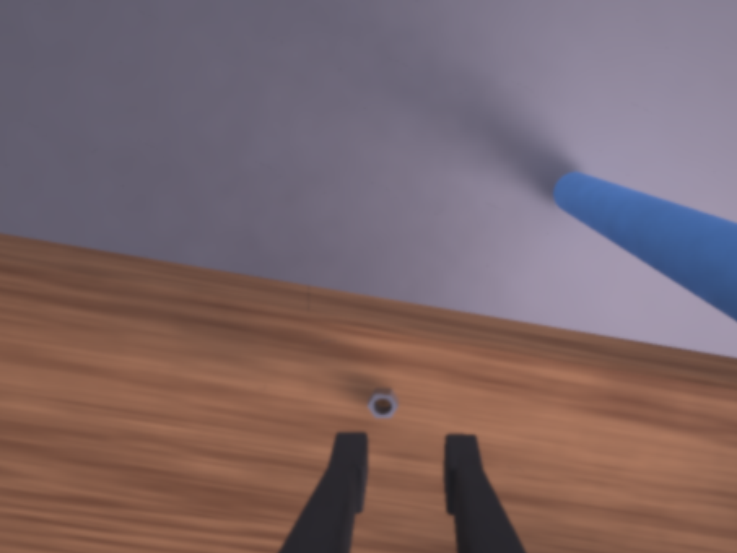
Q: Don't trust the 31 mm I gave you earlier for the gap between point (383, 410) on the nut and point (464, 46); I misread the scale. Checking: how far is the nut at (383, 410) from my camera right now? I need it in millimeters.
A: 179 mm
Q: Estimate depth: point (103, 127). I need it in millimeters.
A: 1124 mm
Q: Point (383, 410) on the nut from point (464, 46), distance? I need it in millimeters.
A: 977 mm
